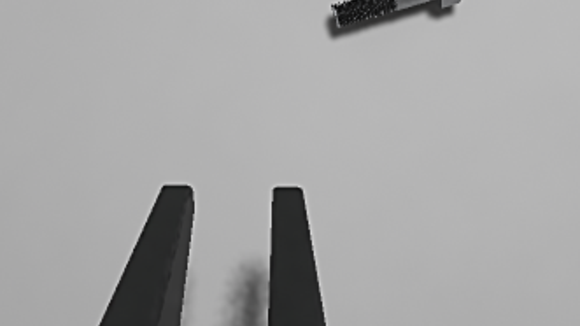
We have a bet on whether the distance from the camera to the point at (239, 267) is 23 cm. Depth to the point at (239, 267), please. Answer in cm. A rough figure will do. ~20 cm
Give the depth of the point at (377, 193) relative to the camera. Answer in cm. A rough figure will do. ~20 cm
